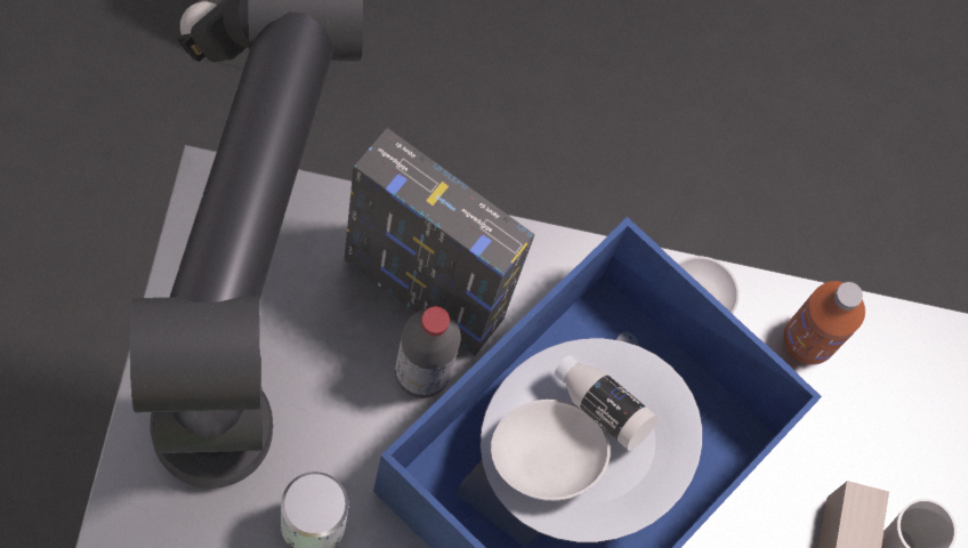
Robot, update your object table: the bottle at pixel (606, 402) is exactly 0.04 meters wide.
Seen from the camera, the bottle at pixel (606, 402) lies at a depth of 1.6 meters.
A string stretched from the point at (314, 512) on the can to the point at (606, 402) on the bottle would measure 0.28 meters.
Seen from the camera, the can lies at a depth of 1.59 meters.
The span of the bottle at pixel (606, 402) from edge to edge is 0.04 meters.
